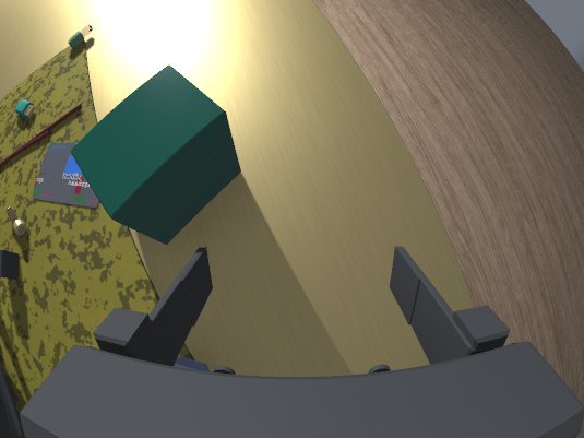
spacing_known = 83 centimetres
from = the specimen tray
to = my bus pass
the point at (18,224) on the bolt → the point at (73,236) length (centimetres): 6.5
